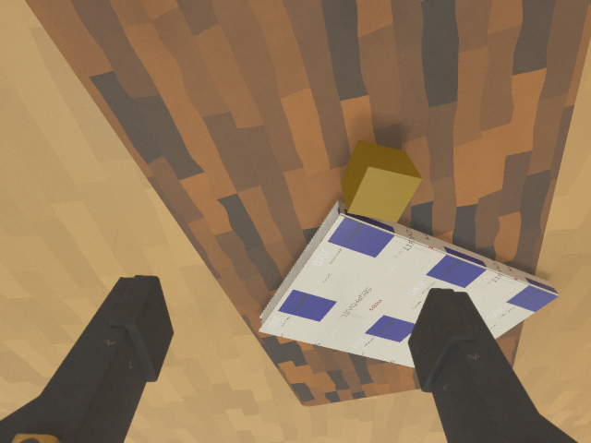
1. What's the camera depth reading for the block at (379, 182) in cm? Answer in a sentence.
The camera is 16.4 cm from the block at (379, 182).
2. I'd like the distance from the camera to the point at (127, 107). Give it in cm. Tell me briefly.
Approximately 16.6 cm.
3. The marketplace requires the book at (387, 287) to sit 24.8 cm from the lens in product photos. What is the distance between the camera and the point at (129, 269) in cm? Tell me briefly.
23.9 cm.
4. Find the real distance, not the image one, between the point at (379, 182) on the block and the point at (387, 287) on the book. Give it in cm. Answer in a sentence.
It's about 10.2 cm.
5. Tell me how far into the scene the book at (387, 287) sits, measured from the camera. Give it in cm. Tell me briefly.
Somewhere near 23.8 cm.
